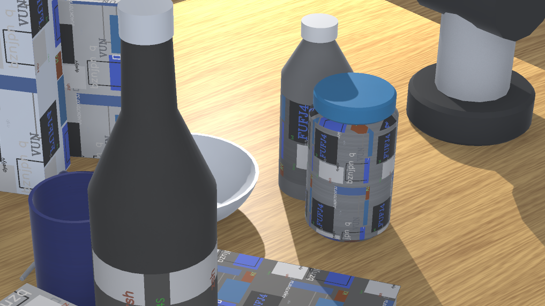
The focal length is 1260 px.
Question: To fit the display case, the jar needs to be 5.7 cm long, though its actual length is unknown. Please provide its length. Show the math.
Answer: Distance ≈ 101.0 cm
Edge pixels: (348, 242), (355, 72)
Size in pixels = √((355 − 348)² + (242 − 72)²) = 170 px
True size = distance × size in pixels ÷ focal length = 101.0 × 170 ÷ 1260 = 13.6 cm
